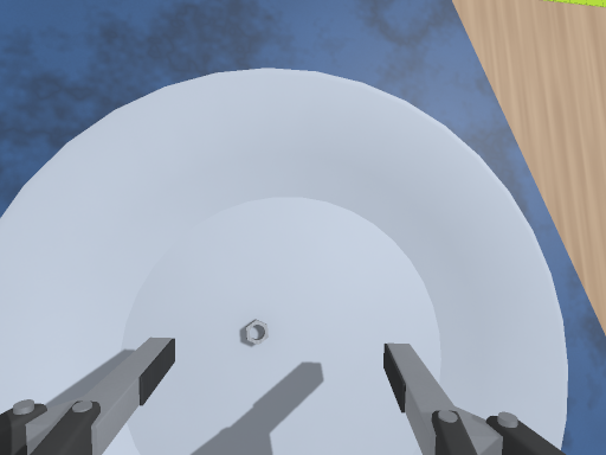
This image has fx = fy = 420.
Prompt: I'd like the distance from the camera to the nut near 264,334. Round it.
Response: 19 cm.

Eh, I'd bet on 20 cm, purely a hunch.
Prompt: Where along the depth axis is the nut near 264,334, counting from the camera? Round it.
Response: Maybe 19 cm.

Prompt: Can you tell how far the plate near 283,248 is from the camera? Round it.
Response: Roughly 20 cm from the viewpoint.

